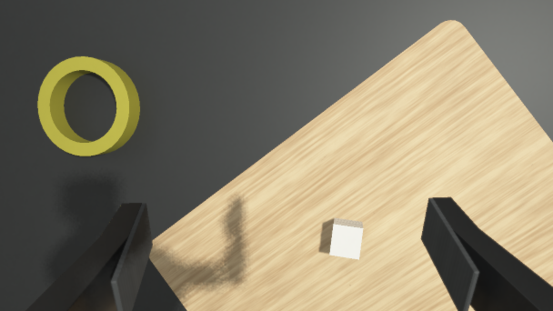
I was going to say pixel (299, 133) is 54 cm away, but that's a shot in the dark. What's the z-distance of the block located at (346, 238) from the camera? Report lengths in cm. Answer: 43.6 cm
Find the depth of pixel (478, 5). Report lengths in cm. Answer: 42.8 cm
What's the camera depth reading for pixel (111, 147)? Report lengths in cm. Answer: 47.6 cm
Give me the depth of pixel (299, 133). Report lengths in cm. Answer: 46.4 cm
